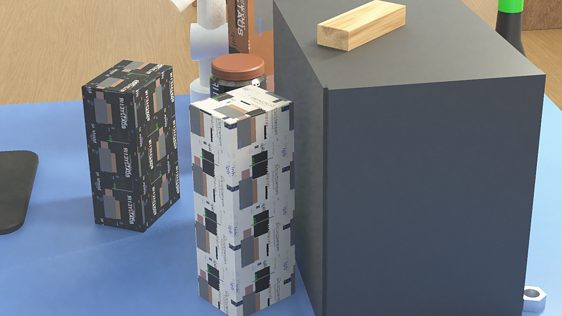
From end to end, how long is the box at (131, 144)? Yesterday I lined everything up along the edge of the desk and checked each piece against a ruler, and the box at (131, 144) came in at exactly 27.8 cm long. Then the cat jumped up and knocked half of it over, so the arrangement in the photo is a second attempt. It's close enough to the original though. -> 27.8 cm
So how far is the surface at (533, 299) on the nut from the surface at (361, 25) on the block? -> ~45.1 cm
